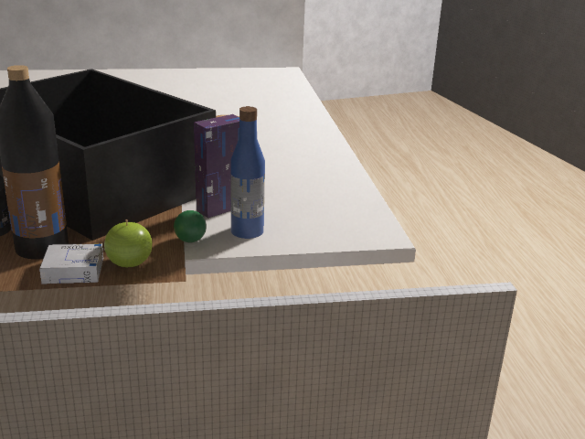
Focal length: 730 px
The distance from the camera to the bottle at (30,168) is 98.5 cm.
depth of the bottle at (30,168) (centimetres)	98.5
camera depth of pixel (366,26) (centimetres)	369.3
